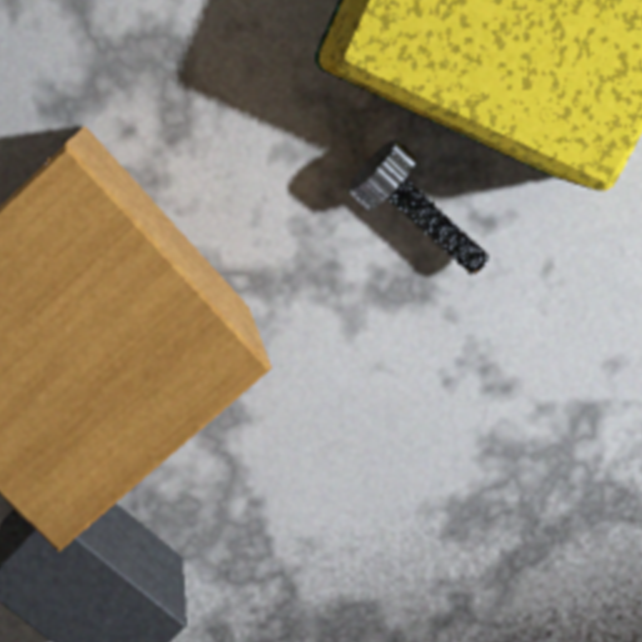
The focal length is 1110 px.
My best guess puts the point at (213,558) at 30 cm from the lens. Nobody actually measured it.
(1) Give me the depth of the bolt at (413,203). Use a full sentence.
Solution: The distance from the camera to the bolt at (413,203) is 23.5 cm.
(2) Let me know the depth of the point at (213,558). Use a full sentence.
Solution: The z-distance from the camera to the point at (213,558) is 25.7 cm.
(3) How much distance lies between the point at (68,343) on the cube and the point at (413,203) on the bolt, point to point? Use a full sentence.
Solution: In the real scene, the point at (68,343) on the cube and the point at (413,203) on the bolt are separated by 8.3 cm, point to point.
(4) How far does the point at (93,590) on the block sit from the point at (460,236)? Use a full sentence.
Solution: Taking depth into account, the point at (93,590) on the block and the point at (460,236) are 10.6 cm apart.
